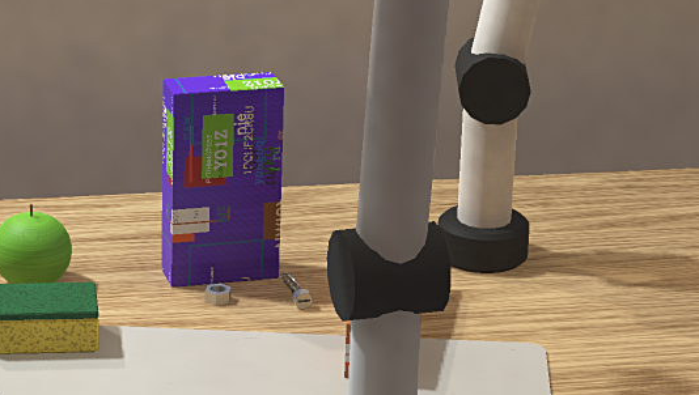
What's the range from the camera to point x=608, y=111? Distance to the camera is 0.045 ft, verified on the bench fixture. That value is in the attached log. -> That 0.045 ft doesn't fit this picture. I'd estimate 9 ft.
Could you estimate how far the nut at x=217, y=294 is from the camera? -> 7 ft.
